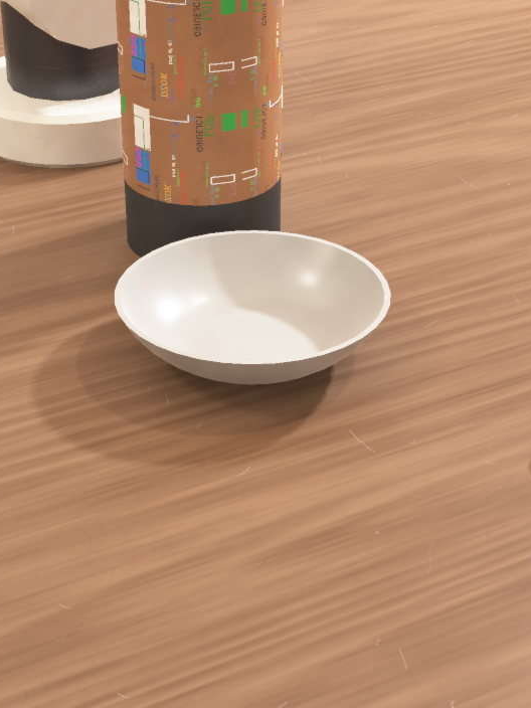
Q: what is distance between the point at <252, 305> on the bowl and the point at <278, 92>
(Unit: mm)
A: 117 millimetres
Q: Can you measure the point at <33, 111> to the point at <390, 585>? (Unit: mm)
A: 456 millimetres
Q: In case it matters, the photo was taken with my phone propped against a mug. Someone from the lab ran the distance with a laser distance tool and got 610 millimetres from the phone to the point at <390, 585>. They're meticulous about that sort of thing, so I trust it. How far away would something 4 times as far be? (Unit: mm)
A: 2440 millimetres
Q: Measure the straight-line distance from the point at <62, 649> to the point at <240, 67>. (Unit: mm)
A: 336 millimetres
